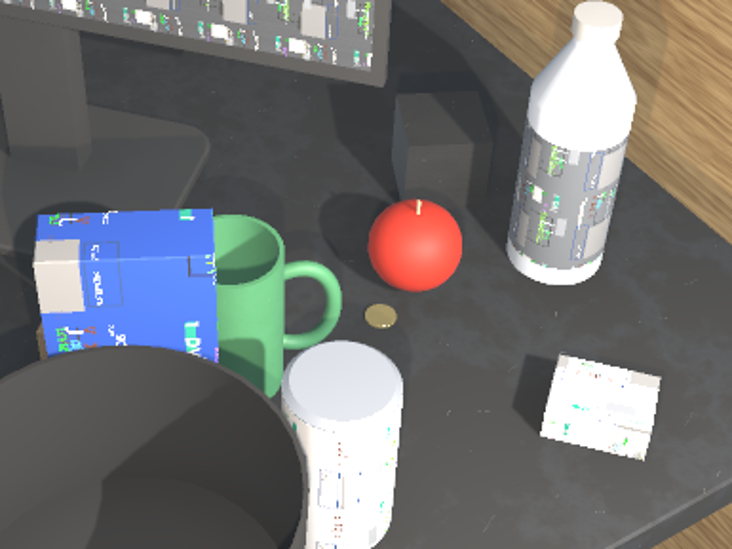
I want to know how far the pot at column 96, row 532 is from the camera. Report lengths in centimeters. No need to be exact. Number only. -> 84
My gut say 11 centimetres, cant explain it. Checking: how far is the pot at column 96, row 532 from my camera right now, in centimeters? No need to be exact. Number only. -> 84
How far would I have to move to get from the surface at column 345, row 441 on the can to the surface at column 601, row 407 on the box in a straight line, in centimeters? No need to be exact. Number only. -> 21
